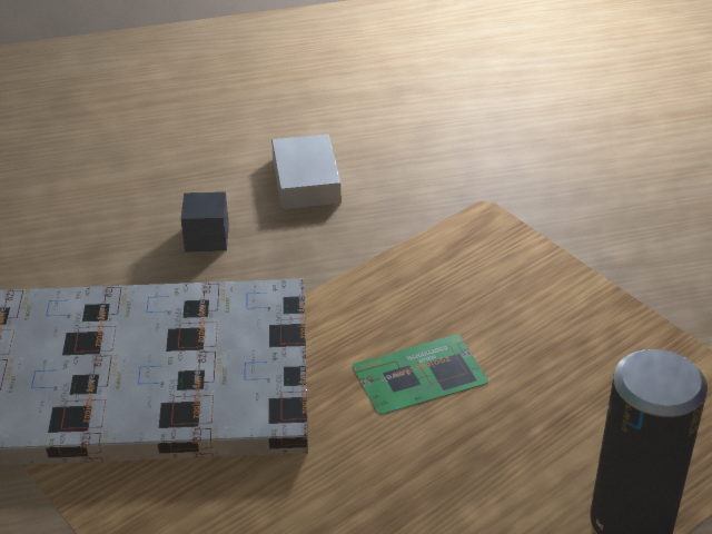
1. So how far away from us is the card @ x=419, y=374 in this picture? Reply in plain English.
The card @ x=419, y=374 sits 923mm from the camera.
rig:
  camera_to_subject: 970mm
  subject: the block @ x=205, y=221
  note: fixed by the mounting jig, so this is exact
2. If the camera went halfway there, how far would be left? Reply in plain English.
It works out to 485mm.
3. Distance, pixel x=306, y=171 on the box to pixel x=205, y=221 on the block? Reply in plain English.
The straight-line distance between pixel x=306, y=171 on the box and pixel x=205, y=221 on the block is 105mm.
